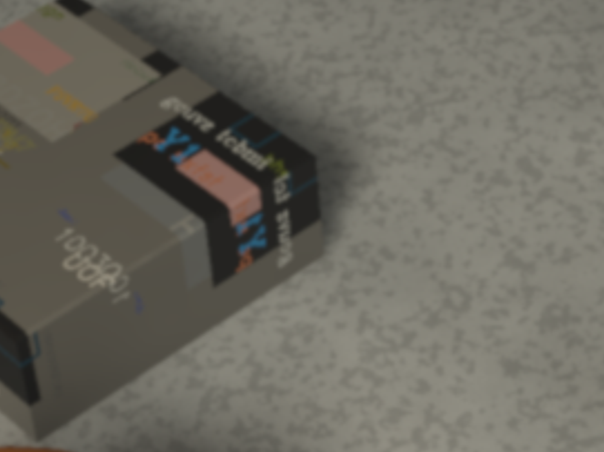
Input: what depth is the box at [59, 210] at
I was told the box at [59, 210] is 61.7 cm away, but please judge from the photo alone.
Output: Approximately 48.2 cm.
